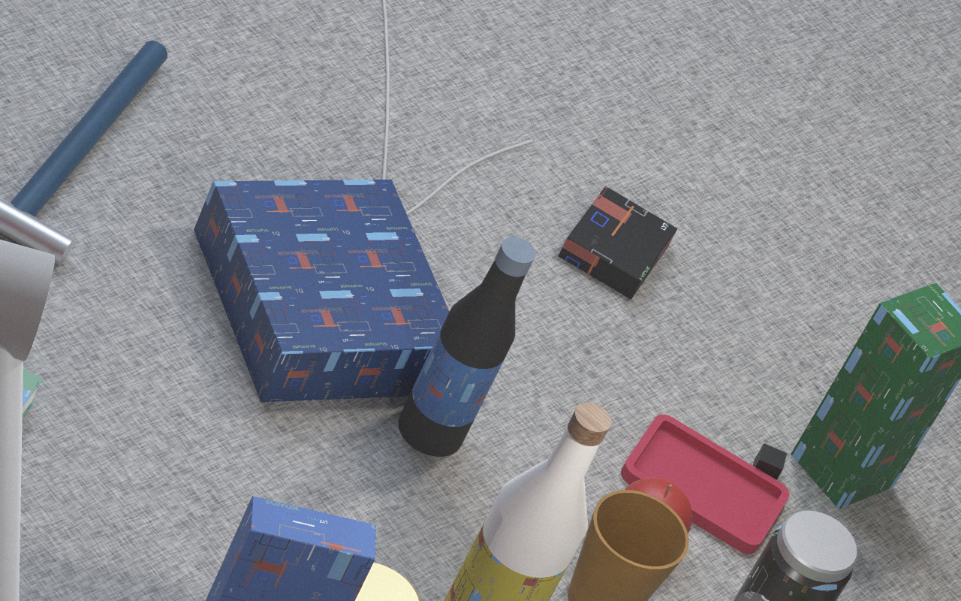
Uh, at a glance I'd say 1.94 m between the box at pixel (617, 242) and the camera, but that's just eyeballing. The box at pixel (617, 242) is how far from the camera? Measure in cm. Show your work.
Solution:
True size ≈ 8.1 cm
Endpoints: (580, 220), (655, 264)
Size in the image = √((655 - 580)² + (264 - 220)²) = 87 px
Focal length ≈ 3700 px
Depth = focal length × true size / size in the image = 3700 × 8.1 / 87 = 344.5 cm
